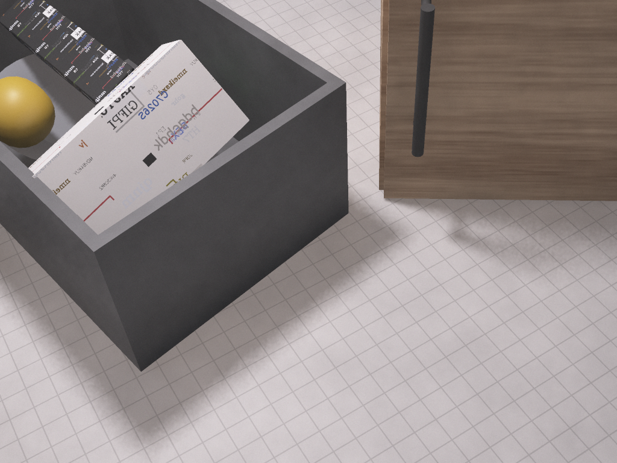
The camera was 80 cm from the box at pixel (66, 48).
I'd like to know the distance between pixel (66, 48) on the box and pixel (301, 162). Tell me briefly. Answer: 26 cm
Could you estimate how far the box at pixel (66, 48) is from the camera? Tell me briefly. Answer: The answer is 80 cm.
